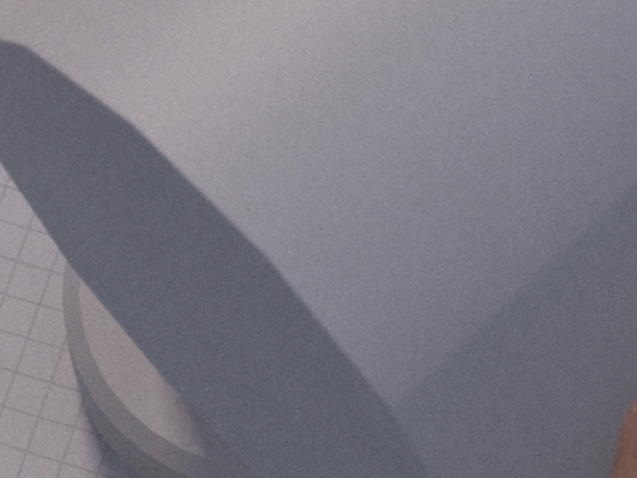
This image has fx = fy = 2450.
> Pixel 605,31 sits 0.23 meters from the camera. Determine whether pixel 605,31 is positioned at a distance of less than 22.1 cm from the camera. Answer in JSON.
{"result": false}
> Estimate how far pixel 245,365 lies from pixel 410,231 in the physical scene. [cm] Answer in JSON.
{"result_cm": 3.9}
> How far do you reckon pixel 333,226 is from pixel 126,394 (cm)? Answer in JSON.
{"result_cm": 39.3}
